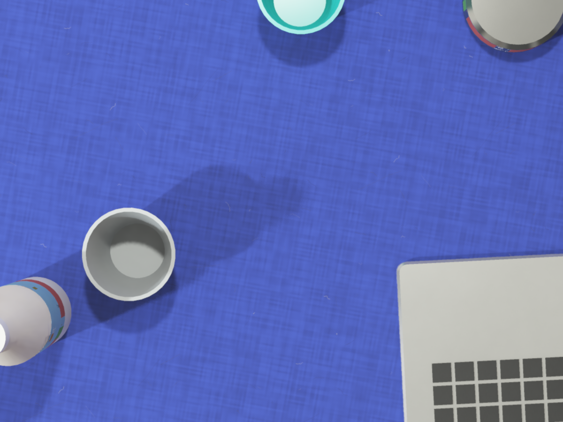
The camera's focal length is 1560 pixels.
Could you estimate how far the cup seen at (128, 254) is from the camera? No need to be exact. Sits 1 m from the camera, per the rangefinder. 1 m
